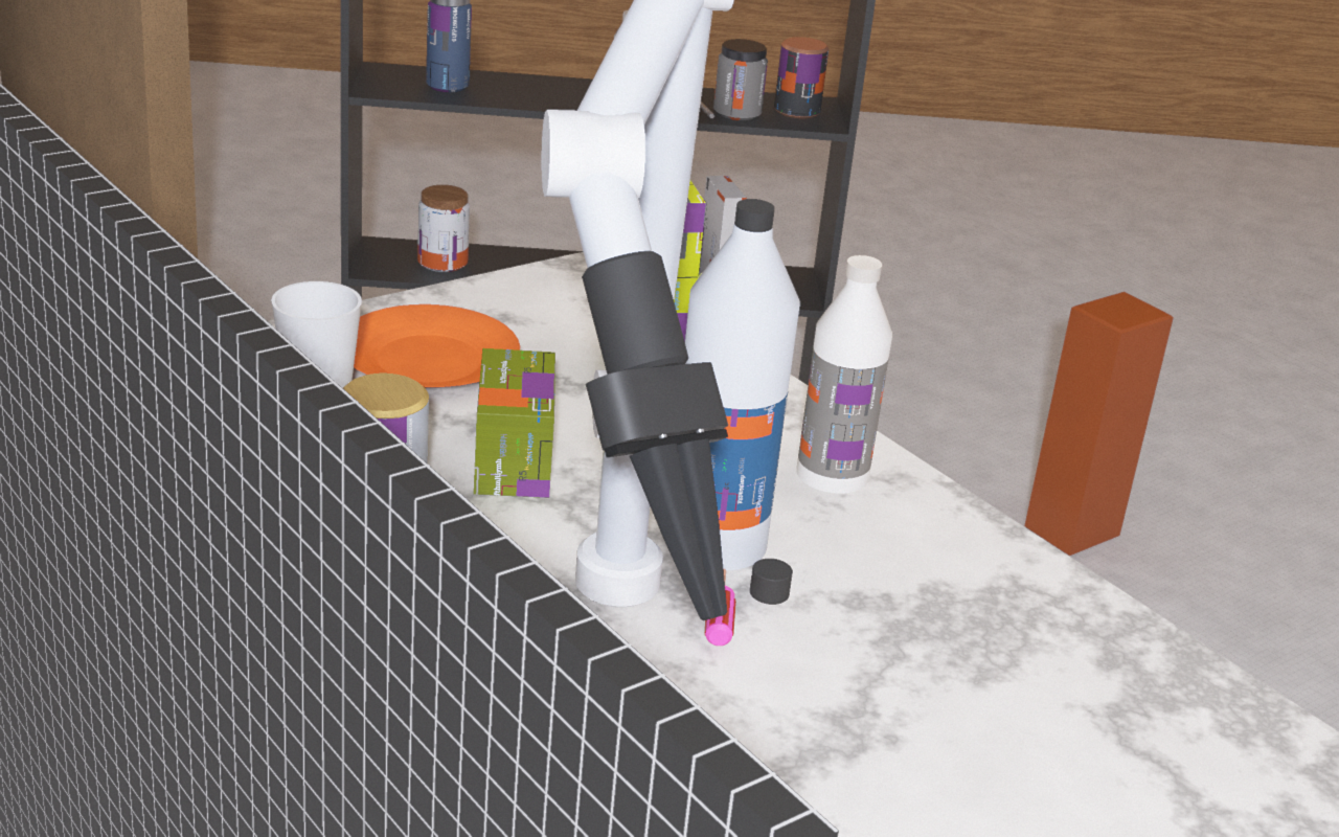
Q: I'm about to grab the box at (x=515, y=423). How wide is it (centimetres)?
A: 7
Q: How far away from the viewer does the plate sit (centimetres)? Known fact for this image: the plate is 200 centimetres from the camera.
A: 200
